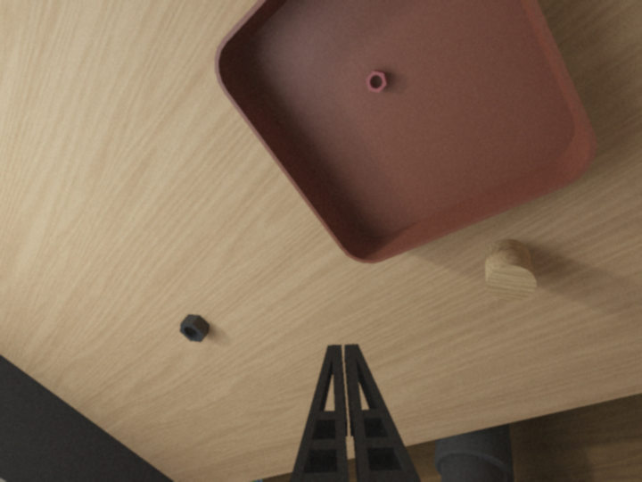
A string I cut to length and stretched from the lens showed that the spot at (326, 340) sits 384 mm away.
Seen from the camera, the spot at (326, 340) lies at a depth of 384 mm.
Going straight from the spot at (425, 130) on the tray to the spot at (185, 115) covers 184 mm.
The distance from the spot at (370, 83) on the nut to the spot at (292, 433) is 457 mm.
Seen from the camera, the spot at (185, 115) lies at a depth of 293 mm.
